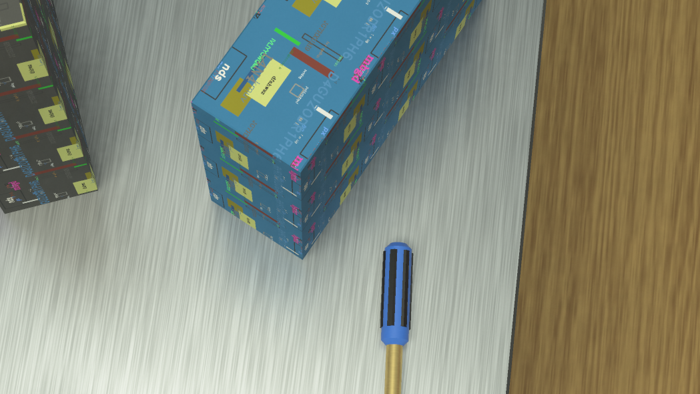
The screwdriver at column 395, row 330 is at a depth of 988 millimetres.
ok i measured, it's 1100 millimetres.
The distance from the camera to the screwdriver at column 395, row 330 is 1100 millimetres.
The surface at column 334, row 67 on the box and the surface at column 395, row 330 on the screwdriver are 216 millimetres apart.
